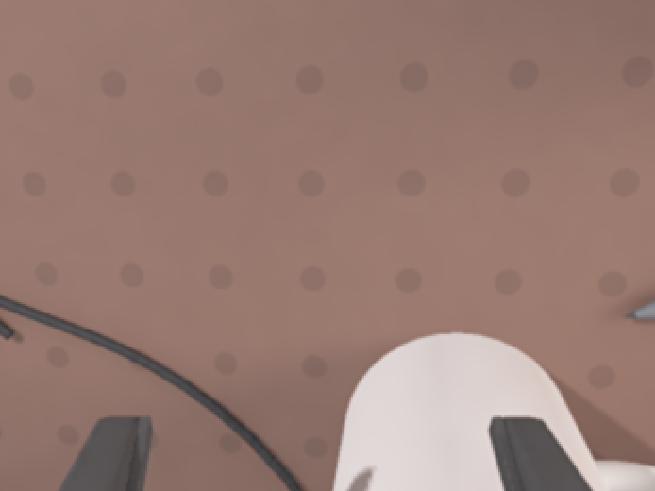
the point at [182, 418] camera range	9.3 inches
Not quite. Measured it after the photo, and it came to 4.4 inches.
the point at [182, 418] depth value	4.4 inches
